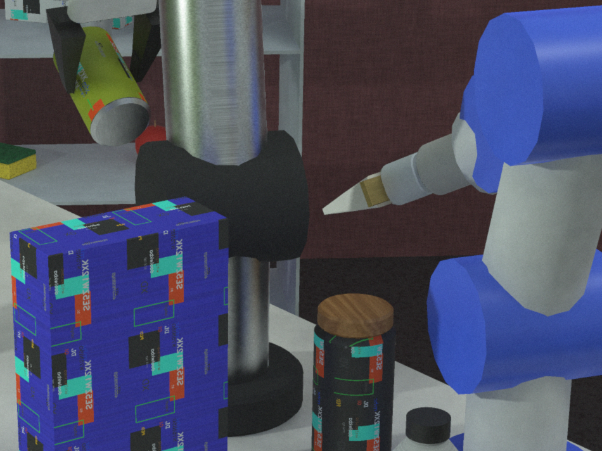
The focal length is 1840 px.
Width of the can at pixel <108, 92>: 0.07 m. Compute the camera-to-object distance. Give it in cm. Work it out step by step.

Actual size ≈ 7.0 cm (given)
Edge pixels: (74, 101), (130, 71)
Size in the image = √((130 - 74)² + (101 - 71)²) = 64 px
Distance = focal length × actual size / size in the image = 1840 × 7.0 / 64 = 201.2 cm
